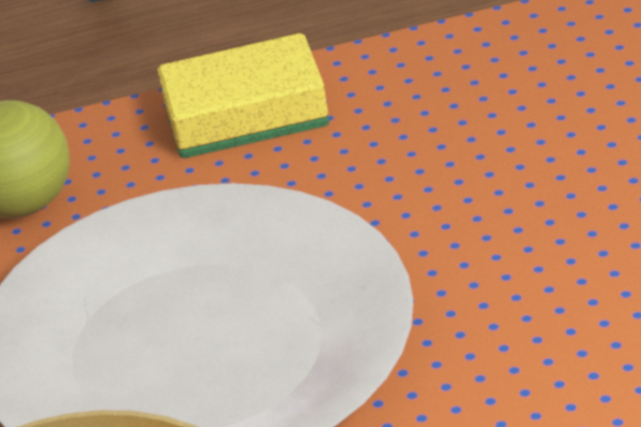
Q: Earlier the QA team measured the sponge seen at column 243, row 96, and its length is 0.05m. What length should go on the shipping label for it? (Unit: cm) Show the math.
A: Actual span ≈ 5.0 cm (from the question)
So the length is 5.0 cm.
